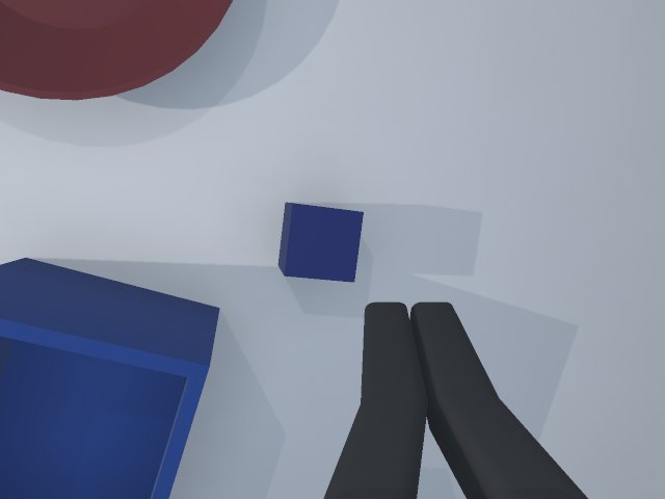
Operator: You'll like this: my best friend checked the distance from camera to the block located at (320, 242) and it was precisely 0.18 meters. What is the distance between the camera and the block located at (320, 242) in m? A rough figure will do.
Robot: 0.18 meters.
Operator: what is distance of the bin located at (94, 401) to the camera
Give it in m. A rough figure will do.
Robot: Approx. 0.19 meters.
